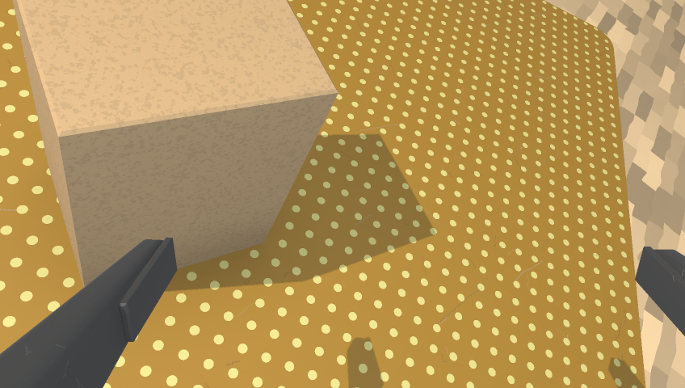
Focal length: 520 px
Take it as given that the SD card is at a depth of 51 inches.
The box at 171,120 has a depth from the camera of 5 inches.
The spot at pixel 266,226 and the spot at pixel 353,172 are 3 inches apart.
